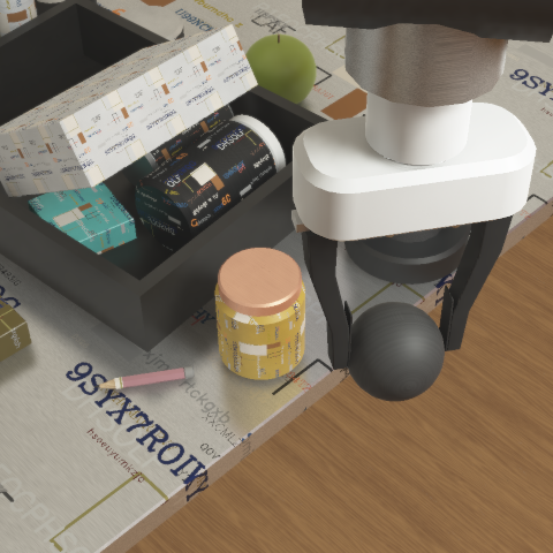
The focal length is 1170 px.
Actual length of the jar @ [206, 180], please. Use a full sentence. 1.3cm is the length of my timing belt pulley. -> The span of the jar @ [206, 180] along its longest direction is 15.7cm.
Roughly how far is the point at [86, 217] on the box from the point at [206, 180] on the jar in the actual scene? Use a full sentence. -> The vector from the point at [86, 217] on the box to the point at [206, 180] on the jar has a length of 13.3cm.
